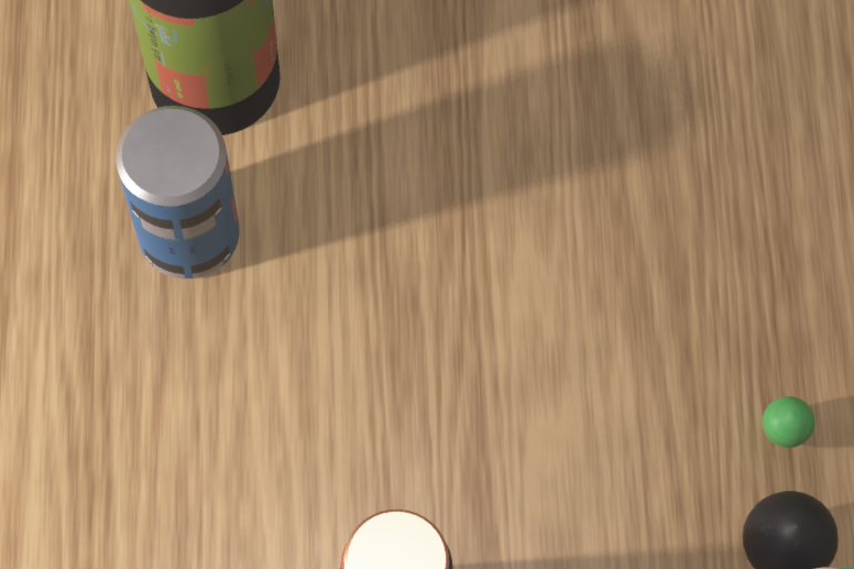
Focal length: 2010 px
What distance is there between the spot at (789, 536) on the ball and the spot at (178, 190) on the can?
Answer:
0.414 metres
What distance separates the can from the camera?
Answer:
1.186 metres
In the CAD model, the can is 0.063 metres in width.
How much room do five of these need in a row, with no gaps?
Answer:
0.315 metres
